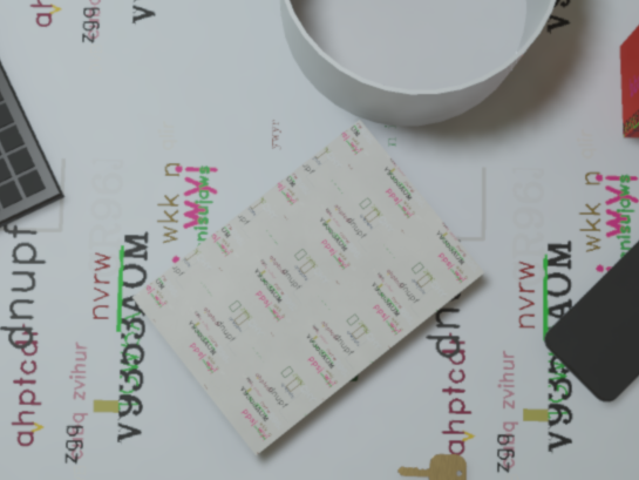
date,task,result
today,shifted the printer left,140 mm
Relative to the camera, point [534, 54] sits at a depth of 1090 mm.
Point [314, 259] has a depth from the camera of 1040 mm.
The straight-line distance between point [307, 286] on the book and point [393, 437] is 130 mm.
